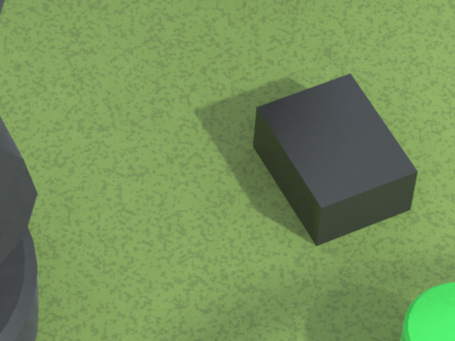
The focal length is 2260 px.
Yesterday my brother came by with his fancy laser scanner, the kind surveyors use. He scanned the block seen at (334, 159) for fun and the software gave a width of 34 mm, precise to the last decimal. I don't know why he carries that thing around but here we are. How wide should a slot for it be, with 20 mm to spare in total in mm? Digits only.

54

